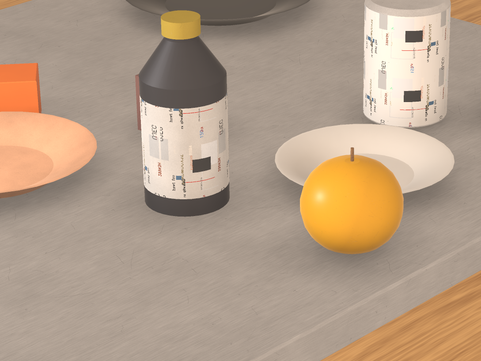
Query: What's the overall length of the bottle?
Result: about 0.16 m
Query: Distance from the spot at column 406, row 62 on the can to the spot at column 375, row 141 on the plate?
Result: about 0.08 m
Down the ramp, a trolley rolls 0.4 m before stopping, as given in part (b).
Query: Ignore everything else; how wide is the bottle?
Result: about 0.07 m
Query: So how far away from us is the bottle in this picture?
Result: about 1.23 m
